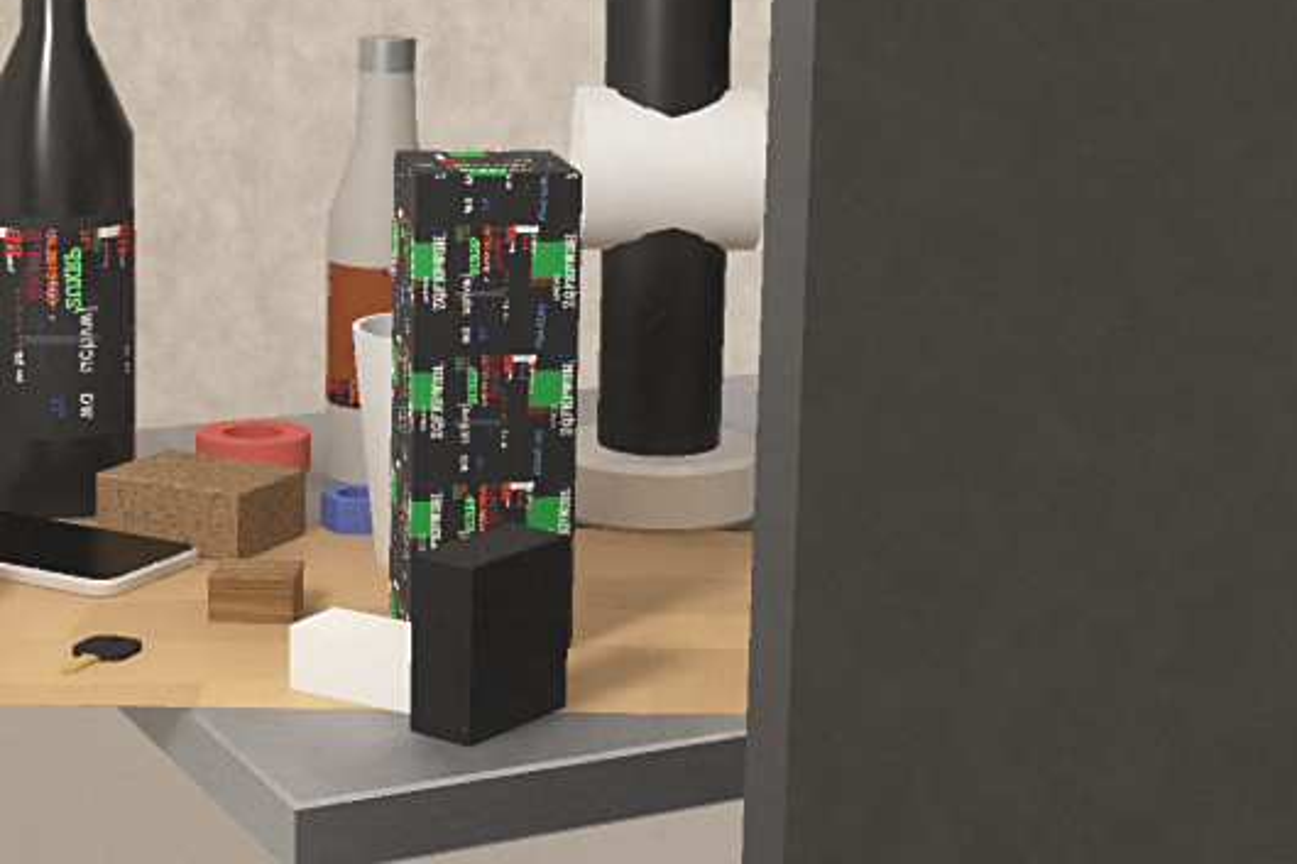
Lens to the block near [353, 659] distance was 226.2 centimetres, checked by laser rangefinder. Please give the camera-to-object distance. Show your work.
Distance from the camera ≈ 226.2 cm (as stated)
No estimate is needed, so the answer is 226.2 cm.
